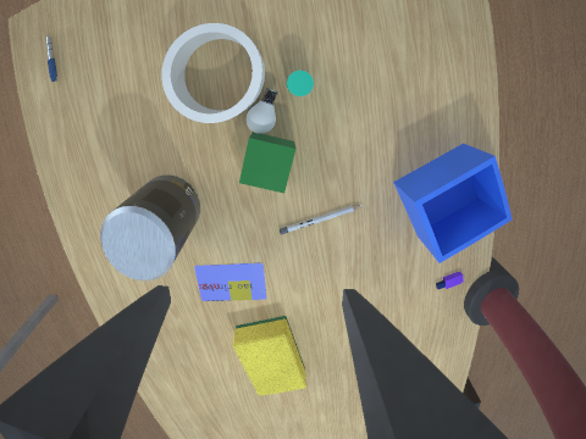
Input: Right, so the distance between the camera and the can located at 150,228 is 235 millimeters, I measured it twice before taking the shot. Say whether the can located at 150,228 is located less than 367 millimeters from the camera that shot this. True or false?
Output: true
